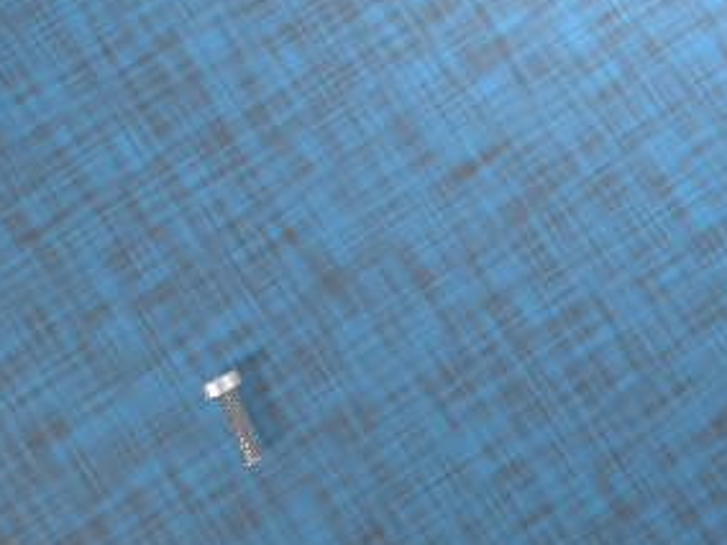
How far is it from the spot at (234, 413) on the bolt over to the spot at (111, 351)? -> 5.9 centimeters
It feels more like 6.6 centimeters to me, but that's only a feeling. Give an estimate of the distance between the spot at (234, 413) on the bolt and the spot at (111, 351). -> 5.9 centimeters
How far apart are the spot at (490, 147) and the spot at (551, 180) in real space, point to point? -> 3 centimeters
